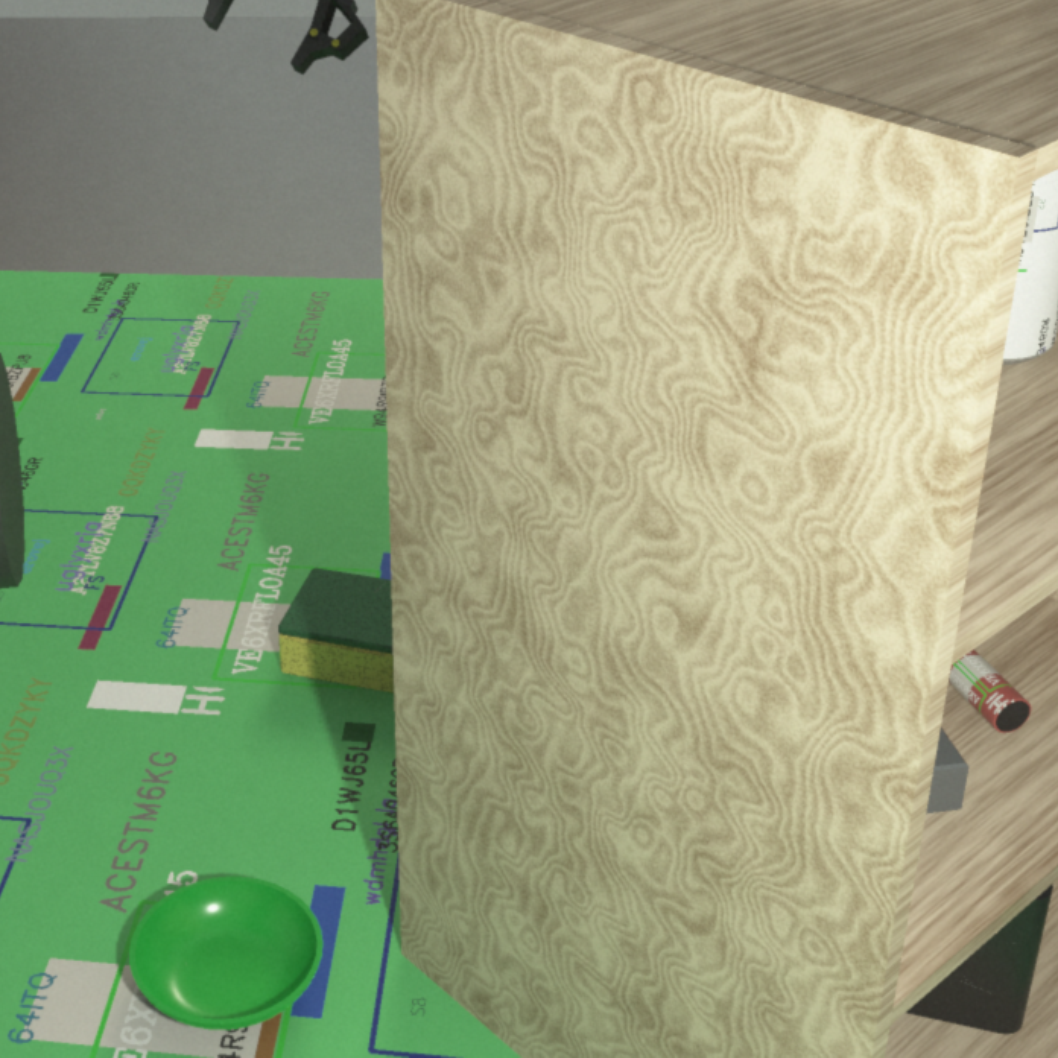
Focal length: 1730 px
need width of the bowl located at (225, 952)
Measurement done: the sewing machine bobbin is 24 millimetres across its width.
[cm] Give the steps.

Distance: about 86.9 cm
Opposite edges: (129, 953), (321, 953)
Apparent size = 321 - 129 = 192 px
Real size = distance * apparent size / focal length = 86.9 * 192 / 1730 = 9.6 cm
